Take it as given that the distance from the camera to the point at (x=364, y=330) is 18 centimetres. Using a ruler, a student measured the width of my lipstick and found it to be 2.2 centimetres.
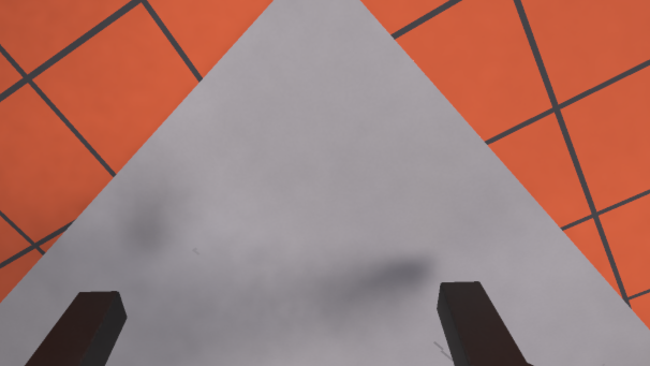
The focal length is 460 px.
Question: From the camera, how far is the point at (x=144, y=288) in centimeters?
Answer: 17 centimetres.

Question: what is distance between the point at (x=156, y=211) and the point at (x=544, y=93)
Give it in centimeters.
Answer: 12.9 centimetres.

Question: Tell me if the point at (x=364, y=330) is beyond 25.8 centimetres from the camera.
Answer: No.

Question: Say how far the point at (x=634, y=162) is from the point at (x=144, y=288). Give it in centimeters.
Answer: 17.4 centimetres.

